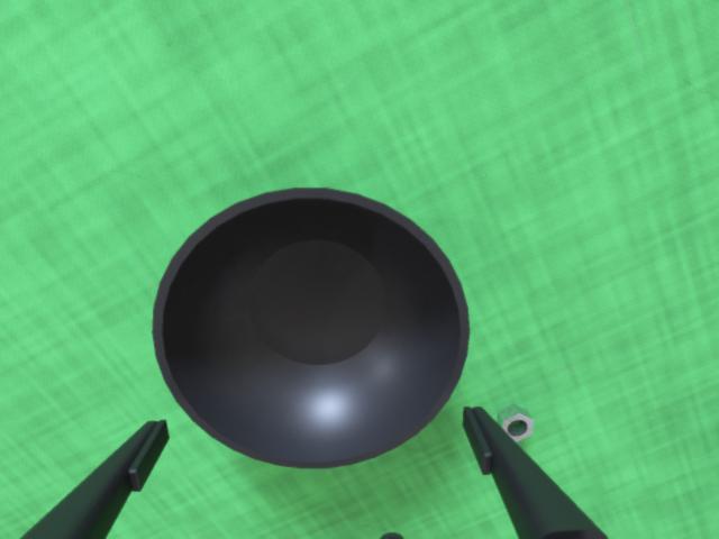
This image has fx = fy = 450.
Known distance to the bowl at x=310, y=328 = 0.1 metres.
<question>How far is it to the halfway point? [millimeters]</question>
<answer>It works out to 50 mm.</answer>
